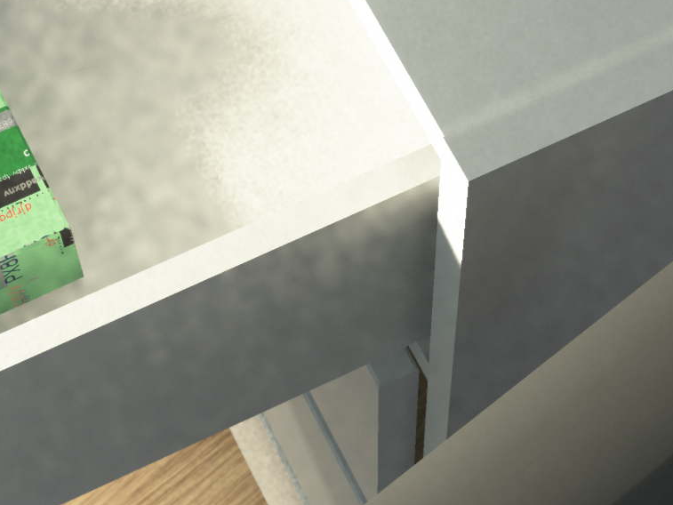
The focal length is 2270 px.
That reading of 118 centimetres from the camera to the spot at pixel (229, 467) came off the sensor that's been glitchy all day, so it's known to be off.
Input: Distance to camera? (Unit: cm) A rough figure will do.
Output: 98 centimetres
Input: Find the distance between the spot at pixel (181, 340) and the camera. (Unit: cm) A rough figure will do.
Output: 52 centimetres
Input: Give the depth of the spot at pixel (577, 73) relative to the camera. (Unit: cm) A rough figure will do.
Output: 48 centimetres
